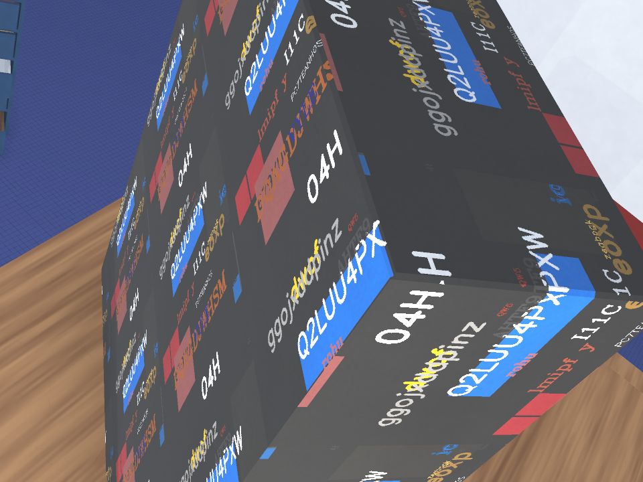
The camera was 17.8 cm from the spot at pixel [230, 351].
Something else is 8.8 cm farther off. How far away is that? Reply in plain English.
It works out to 26.6 cm.
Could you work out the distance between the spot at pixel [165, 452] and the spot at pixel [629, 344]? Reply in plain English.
I get 308.6 cm.
